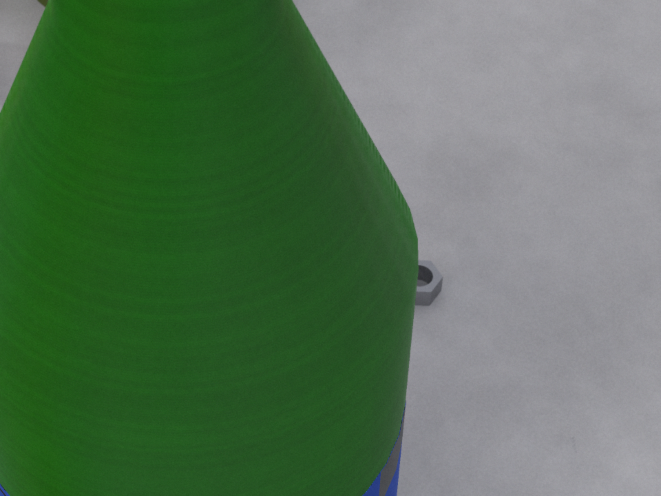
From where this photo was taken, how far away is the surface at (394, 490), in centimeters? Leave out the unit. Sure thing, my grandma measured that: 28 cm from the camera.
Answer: 28
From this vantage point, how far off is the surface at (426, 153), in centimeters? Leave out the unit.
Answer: 51.5
